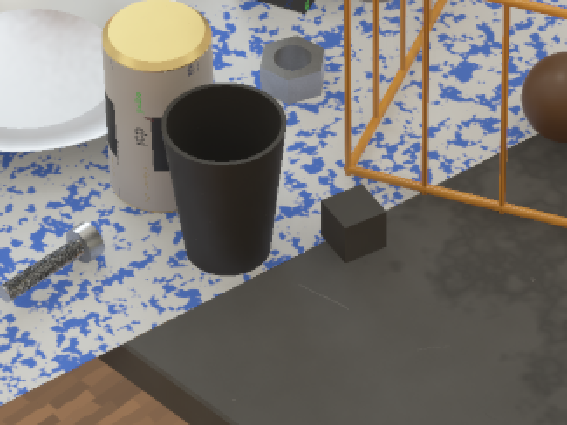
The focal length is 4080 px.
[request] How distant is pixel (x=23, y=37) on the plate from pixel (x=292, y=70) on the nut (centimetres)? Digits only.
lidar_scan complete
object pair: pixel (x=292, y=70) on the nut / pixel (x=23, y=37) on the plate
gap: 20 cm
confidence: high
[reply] 20
